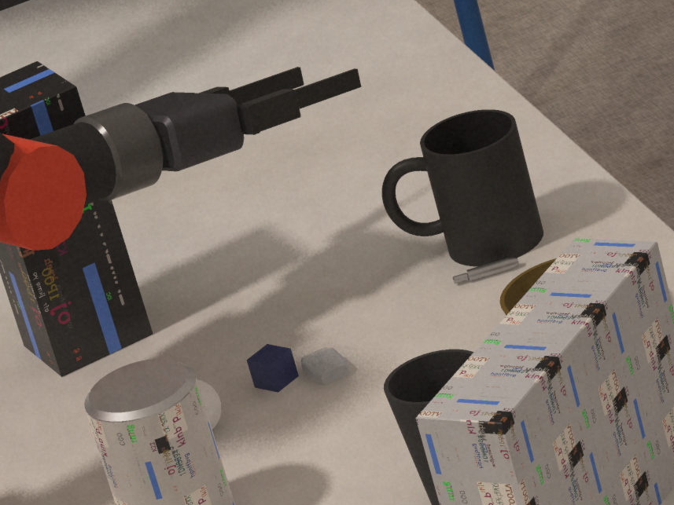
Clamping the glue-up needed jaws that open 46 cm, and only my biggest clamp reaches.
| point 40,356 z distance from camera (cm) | 277 |
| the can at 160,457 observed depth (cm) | 244 |
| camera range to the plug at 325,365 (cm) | 263 |
